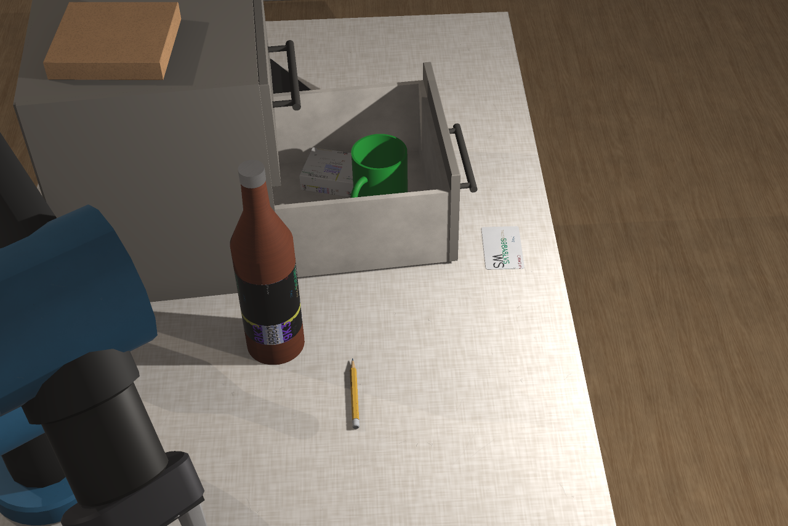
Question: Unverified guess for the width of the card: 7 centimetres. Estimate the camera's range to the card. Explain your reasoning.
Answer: True span ≈ 5.3 cm
Endpoints: (484, 249), (521, 245)
Apparent span = √((521 - 484)² + (249 - 245)²) = 37 px
Focal length ≈ 1120 px
Depth = focal length · true span / apparent span = 1120 · 5.3 / 37 = 160.4 cm
